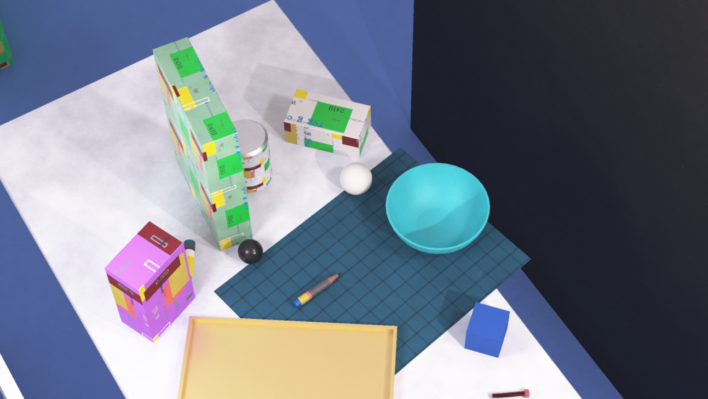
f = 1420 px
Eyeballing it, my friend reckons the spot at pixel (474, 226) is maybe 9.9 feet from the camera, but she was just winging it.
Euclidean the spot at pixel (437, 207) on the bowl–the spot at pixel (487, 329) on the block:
0.9 feet
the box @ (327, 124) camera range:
7.6 feet
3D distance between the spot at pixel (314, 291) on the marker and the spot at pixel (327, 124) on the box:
1 foot
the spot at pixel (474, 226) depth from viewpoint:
7.4 feet
